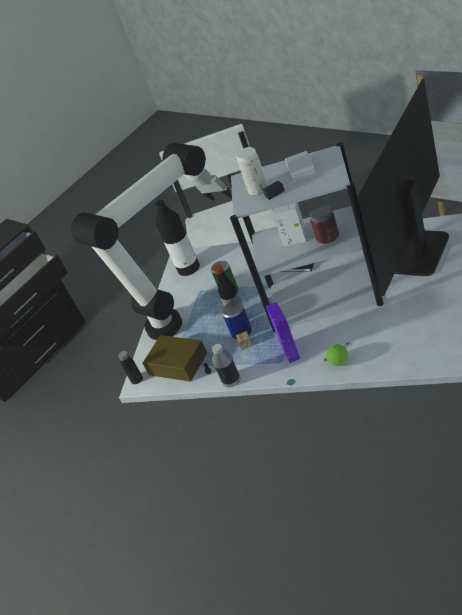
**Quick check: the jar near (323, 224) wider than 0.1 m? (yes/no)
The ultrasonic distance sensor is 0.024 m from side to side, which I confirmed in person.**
No.

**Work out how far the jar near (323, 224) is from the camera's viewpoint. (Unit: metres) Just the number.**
2.4

